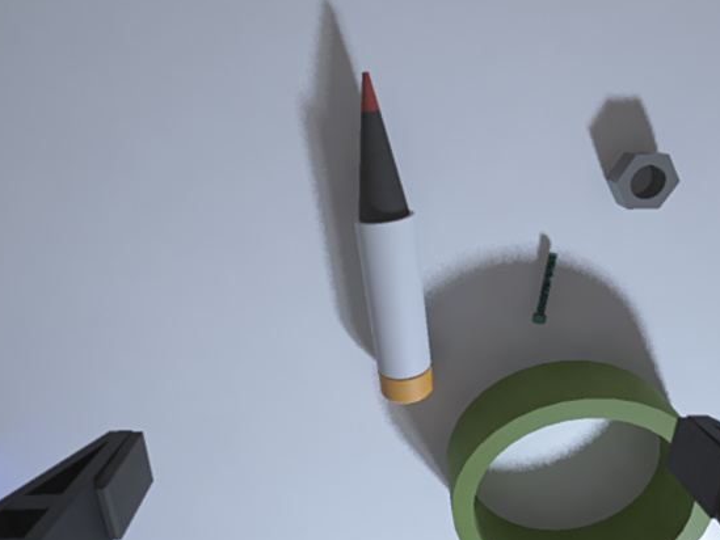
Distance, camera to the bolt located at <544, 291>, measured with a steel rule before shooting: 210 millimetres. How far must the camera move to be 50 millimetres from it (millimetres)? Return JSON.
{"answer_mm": 160}
